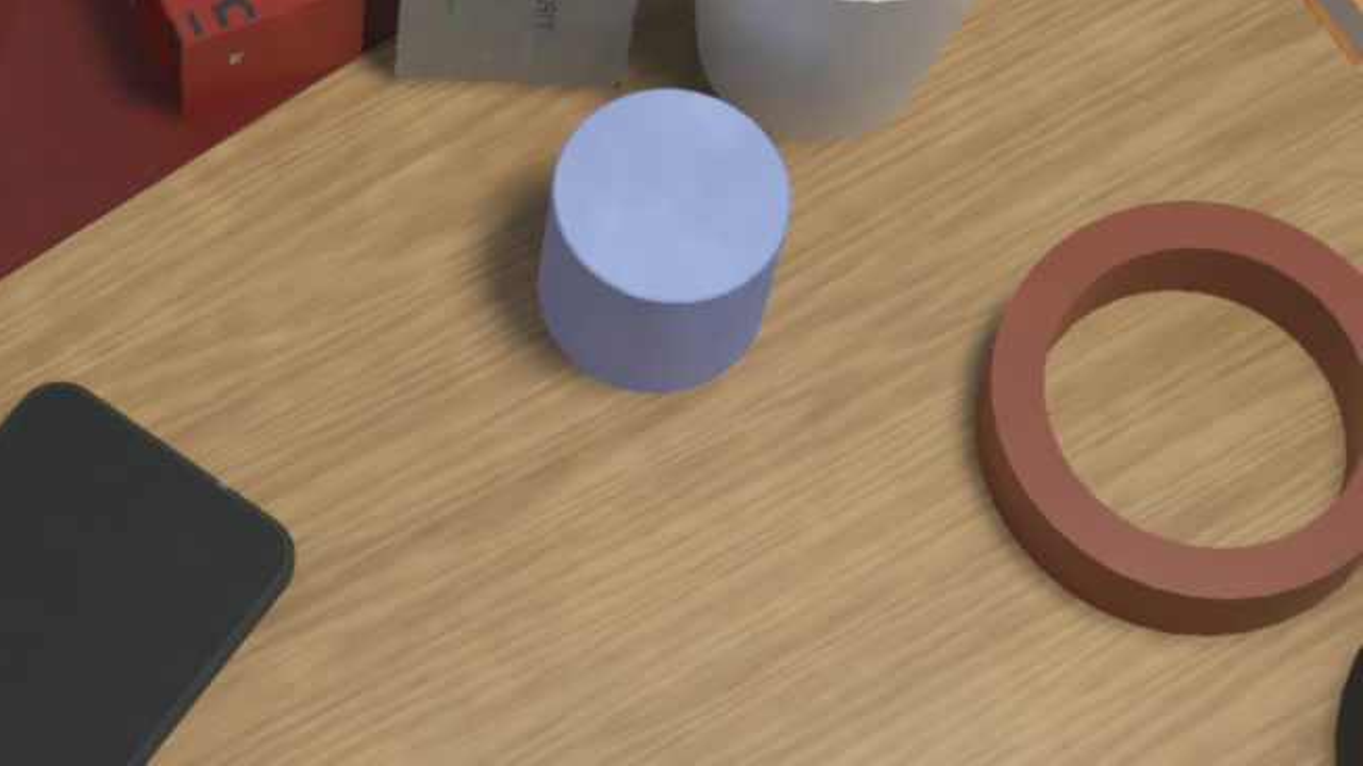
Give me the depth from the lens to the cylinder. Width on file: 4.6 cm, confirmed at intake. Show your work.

Physical size = 4.6 cm (as stated)
Edge pixels: (548, 222), (776, 260)
Apparent size = sqrt((776 - 548)^2 + (260 - 222)^2) = 231 px
Focal length: about 4420 px
Depth = focal length * physical size / apparent size = 4420 * 4.6 / 231 = 88.0 cm
